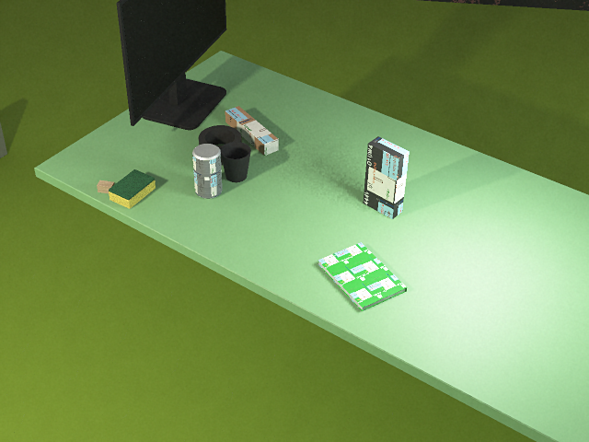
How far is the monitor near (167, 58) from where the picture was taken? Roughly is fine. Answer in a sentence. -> The camera is separated from the monitor near (167, 58) by 2.4 m.
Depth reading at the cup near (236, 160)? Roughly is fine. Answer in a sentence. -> Measured from the camera, the cup near (236, 160) is 2.2 m away.
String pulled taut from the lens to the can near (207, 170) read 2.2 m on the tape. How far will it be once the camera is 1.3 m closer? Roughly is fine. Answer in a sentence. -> That comes to 0.9 m.
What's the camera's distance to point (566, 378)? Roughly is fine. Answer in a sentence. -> Point (566, 378) sits 1.8 m from the camera.
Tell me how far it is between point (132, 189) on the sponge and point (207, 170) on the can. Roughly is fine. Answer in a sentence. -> Measured point to point, point (132, 189) on the sponge and point (207, 170) on the can are 0.2 m apart.
